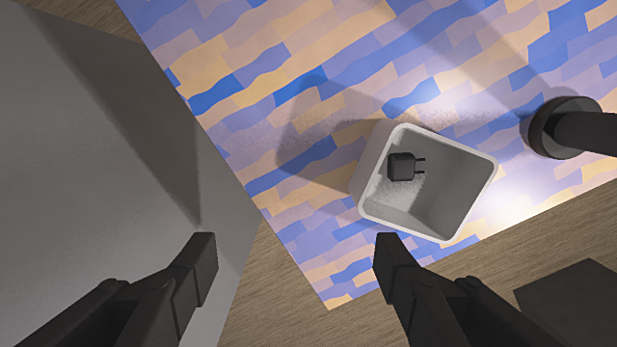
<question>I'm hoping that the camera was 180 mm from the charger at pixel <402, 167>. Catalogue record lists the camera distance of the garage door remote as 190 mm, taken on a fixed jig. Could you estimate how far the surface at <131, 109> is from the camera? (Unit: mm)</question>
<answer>695 mm</answer>
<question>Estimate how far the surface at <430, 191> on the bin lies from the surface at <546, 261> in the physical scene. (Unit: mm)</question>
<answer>1794 mm</answer>
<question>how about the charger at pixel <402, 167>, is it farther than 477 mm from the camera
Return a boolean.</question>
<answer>False</answer>
